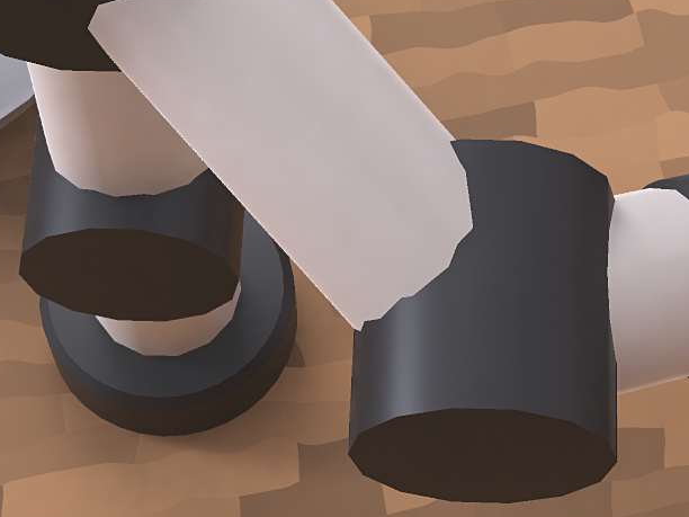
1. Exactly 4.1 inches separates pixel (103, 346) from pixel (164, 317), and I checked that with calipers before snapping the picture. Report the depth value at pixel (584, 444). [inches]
35.9 inches
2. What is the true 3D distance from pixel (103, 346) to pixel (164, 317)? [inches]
4.1 inches
